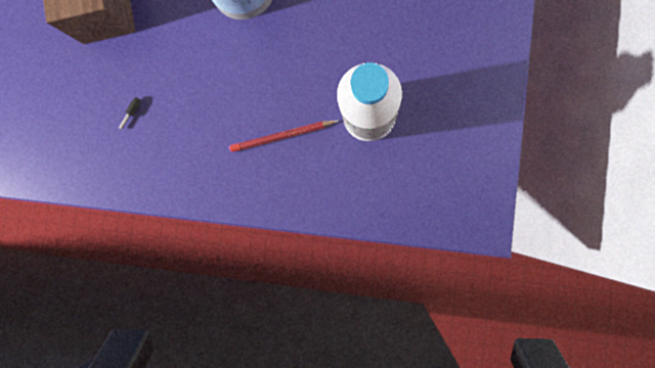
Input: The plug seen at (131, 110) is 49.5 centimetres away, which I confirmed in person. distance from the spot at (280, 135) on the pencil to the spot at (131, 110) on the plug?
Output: Around 16.5 centimetres
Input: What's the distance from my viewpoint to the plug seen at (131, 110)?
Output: 49.5 centimetres
